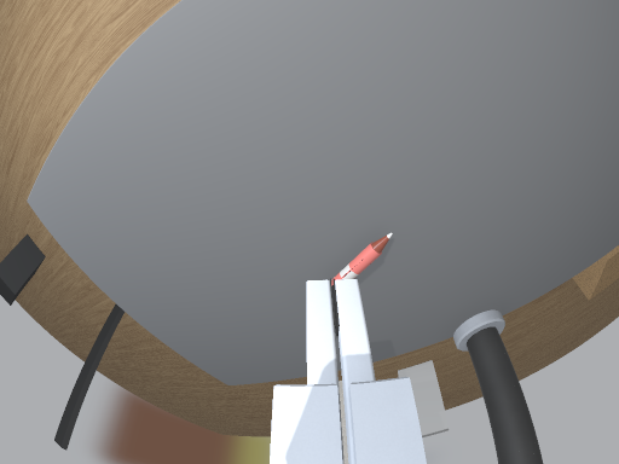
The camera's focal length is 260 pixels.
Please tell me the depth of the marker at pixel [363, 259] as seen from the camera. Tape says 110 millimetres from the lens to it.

110 millimetres

